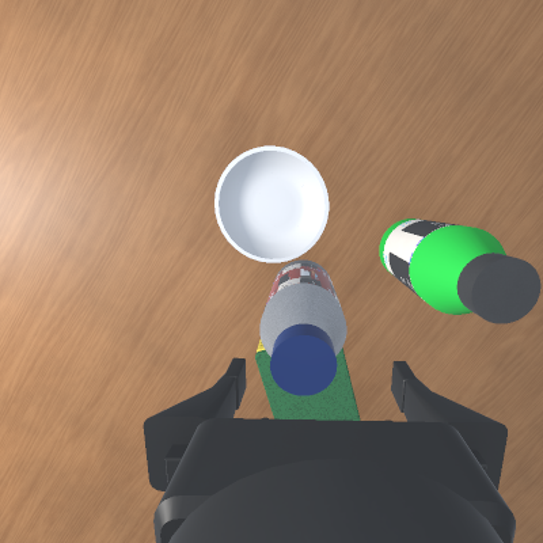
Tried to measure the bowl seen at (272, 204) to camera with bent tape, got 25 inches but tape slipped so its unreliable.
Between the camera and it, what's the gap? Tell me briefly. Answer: Close to 9.5 inches.
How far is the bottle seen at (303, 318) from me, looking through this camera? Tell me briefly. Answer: Estimated at 6 inches.
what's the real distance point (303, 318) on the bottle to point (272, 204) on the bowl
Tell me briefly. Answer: Approximately 4.7 inches.
